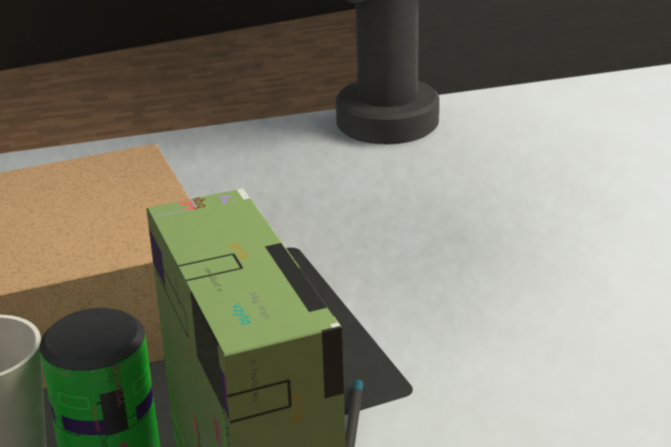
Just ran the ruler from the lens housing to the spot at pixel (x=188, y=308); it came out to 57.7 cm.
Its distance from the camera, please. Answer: 57.7 cm
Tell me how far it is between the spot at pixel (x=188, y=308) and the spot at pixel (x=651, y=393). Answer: Approx. 37.8 cm
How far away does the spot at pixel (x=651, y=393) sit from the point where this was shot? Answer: Approx. 80.3 cm
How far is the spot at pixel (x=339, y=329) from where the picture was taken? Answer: Approx. 53.4 cm
